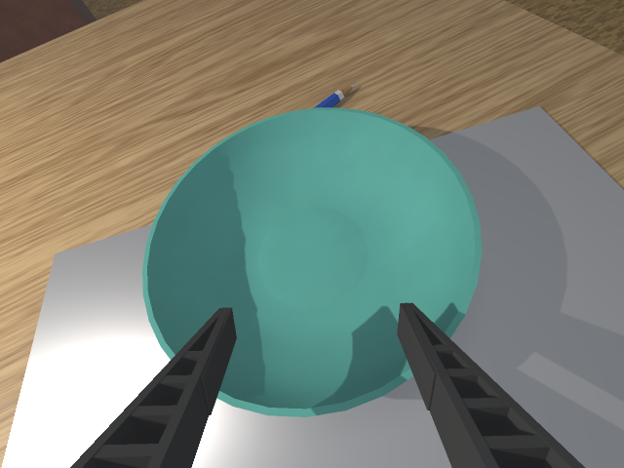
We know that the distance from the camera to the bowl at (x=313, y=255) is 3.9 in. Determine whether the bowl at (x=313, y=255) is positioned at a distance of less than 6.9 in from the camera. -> Yes
